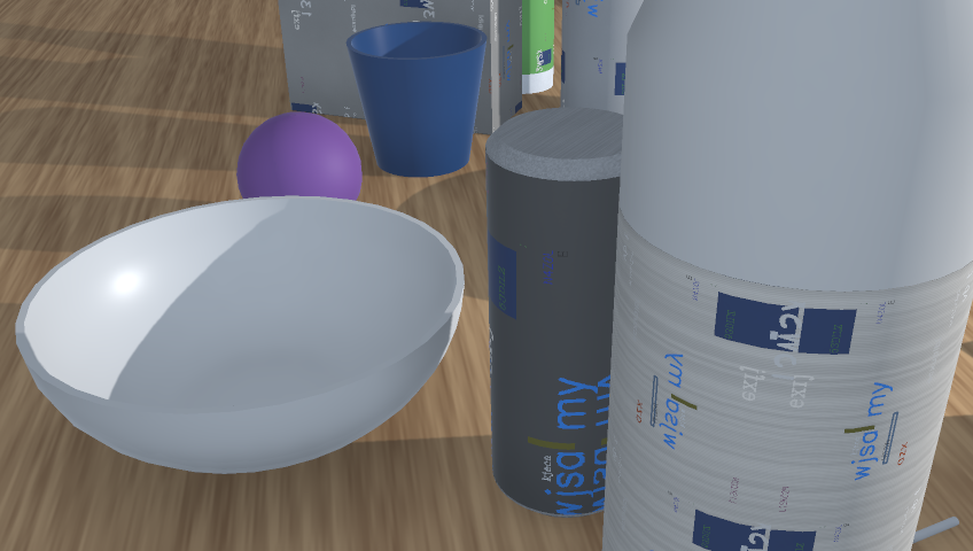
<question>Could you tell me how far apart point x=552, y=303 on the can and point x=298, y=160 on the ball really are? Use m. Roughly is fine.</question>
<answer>0.24 metres</answer>
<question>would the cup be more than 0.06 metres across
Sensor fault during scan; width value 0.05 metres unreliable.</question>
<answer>yes</answer>
